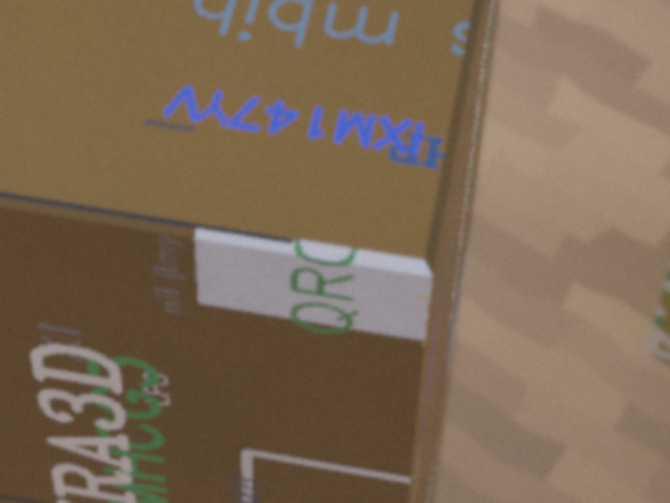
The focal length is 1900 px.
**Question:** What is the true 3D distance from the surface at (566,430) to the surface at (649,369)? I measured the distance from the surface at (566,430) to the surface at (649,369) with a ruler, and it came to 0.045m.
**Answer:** 0.045m

